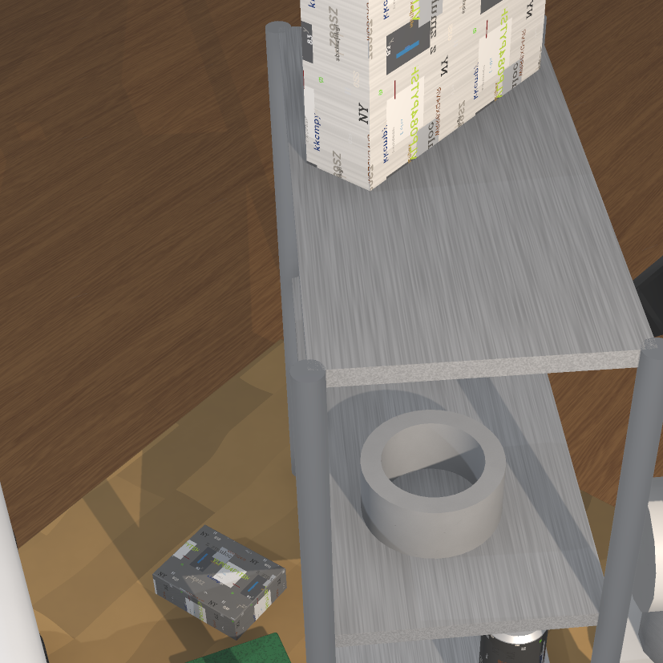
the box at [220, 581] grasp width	102 mm
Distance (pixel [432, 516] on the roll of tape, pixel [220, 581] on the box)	368 mm
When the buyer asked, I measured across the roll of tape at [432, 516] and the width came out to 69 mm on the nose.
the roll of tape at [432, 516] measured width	69 mm
